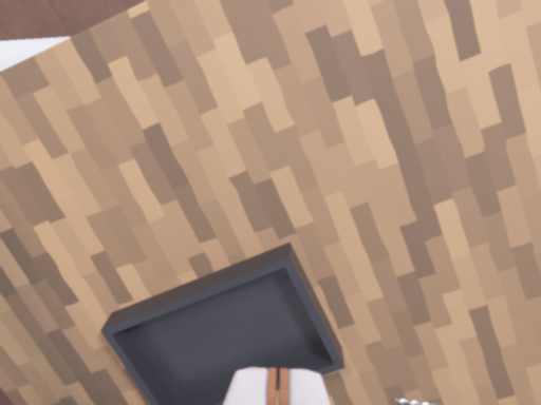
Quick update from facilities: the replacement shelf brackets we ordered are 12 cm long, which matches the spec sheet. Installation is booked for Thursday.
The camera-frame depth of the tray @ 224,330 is 46.2 cm.
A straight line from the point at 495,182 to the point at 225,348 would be 29.2 cm long.
